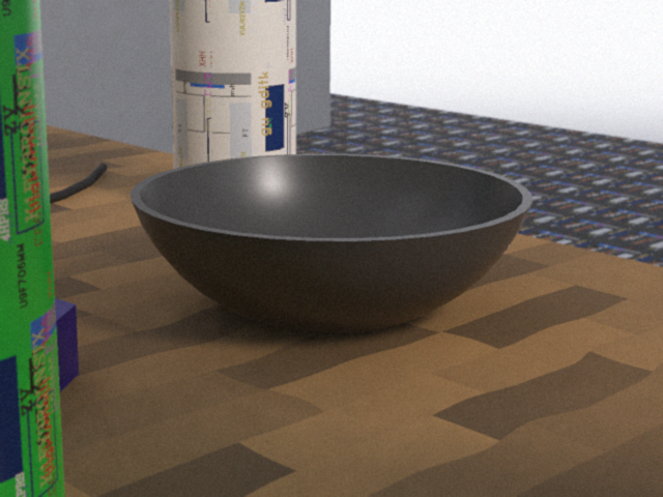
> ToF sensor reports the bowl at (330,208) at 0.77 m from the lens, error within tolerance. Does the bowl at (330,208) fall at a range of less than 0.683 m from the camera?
no
